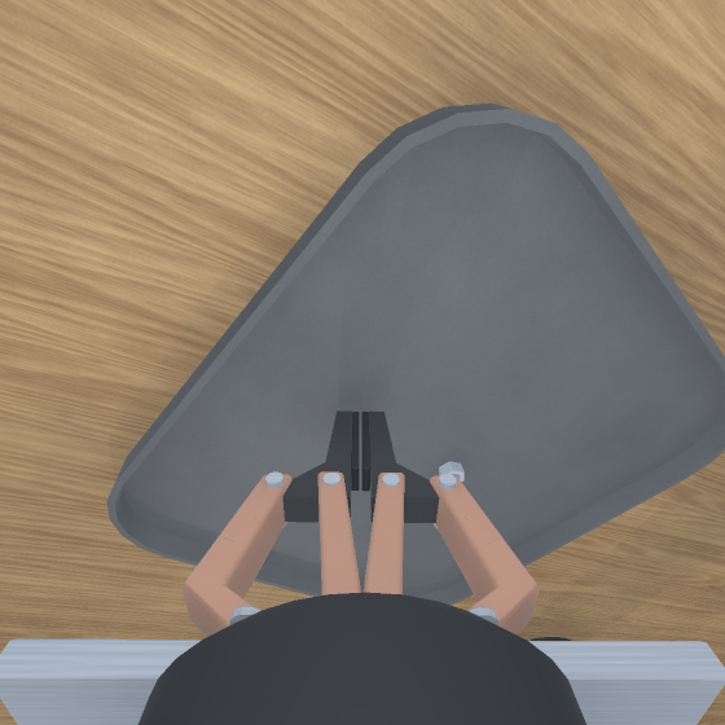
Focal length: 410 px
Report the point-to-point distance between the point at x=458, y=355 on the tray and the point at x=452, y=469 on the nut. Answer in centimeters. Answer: 5.6 centimeters
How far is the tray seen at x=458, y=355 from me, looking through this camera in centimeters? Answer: 13.8 centimeters
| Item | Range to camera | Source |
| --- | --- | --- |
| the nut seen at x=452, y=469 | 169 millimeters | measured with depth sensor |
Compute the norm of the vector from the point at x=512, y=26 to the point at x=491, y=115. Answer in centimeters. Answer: 2 centimeters
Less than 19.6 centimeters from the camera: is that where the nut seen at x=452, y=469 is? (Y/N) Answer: Y
